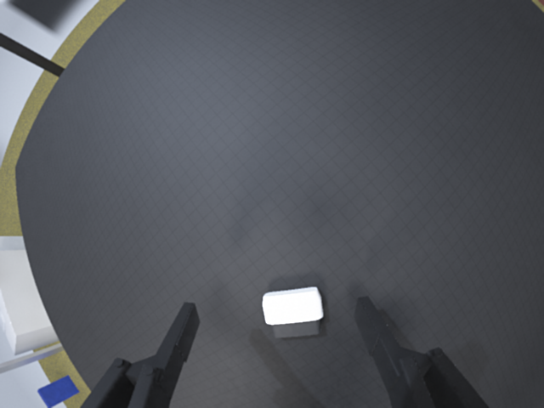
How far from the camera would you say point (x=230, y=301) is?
I'd say 0.151 meters.

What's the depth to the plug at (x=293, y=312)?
Approximately 0.131 meters.

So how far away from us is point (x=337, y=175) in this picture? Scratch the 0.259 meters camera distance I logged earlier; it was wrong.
I'd say 0.143 meters.

